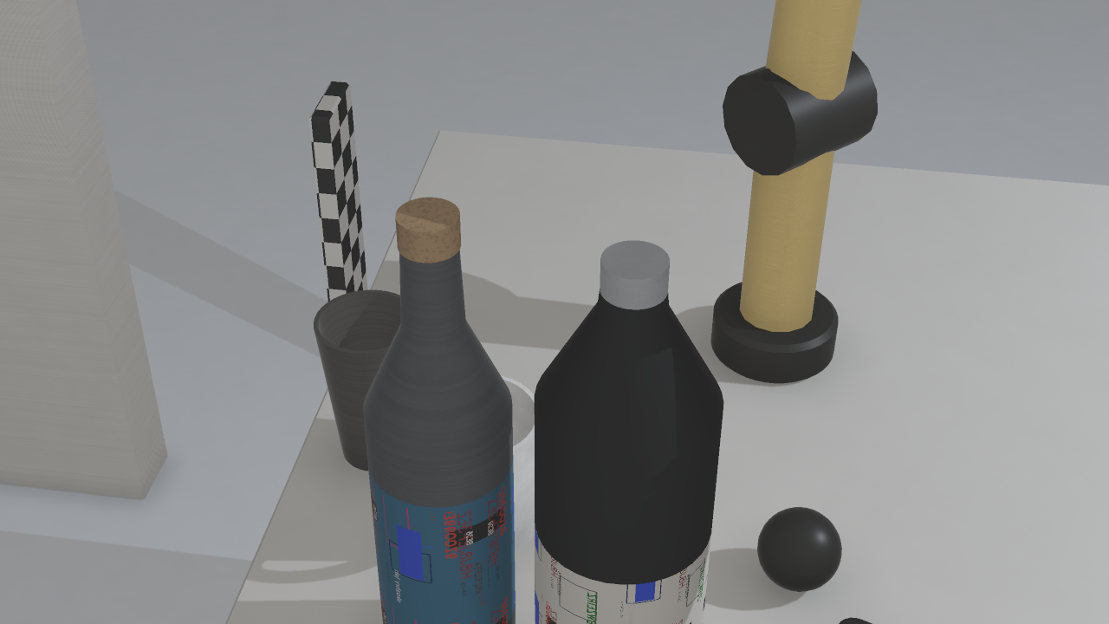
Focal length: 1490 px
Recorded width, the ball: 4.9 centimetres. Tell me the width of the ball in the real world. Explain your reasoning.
True span = 4.9 cm, as given
There's nothing to calculate: the width is 4.9 cm.
